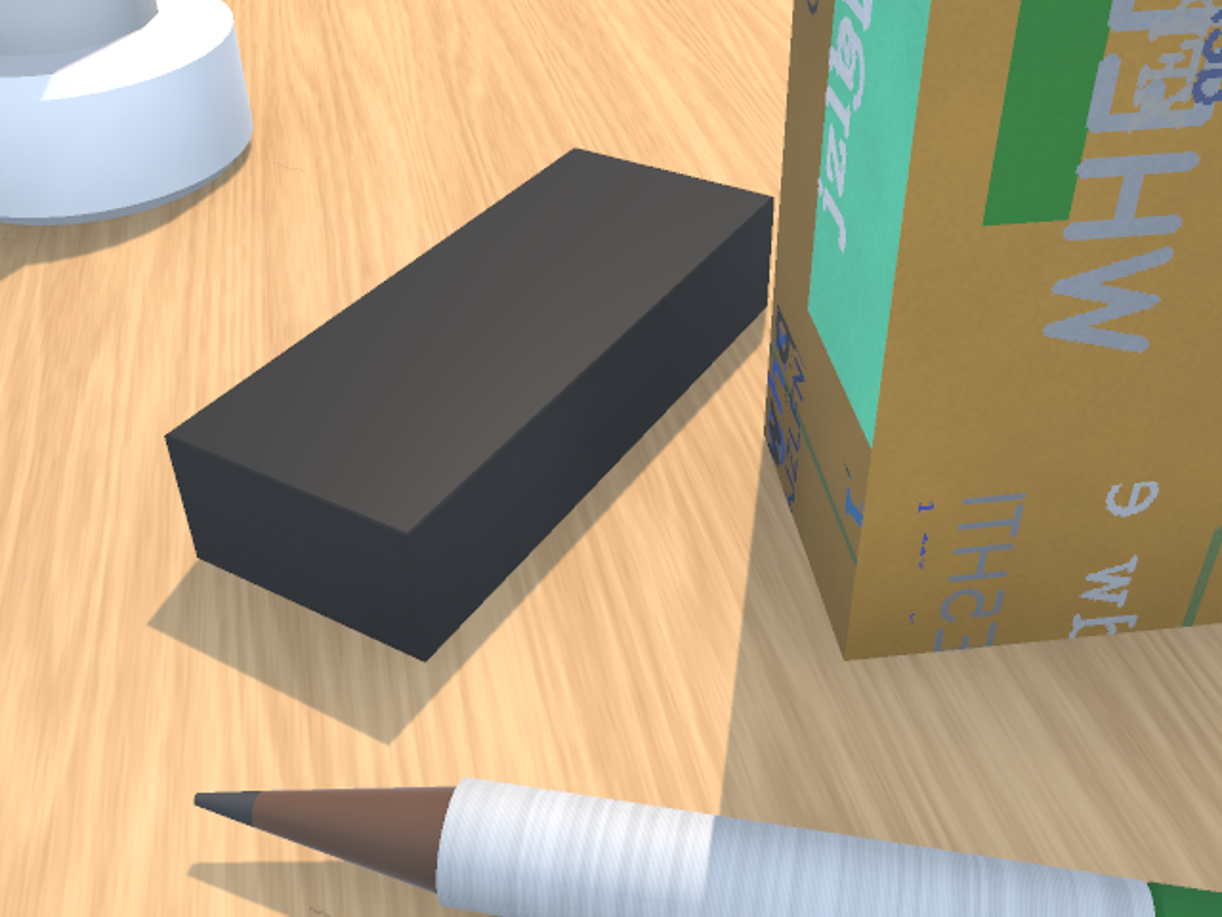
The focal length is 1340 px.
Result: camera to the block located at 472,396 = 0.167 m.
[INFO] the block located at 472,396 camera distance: 0.167 m
